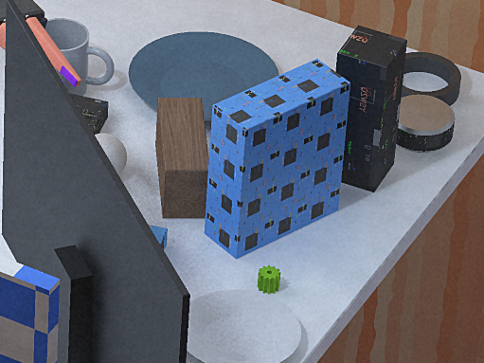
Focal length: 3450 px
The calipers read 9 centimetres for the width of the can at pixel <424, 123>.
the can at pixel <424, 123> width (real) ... 9 centimetres.
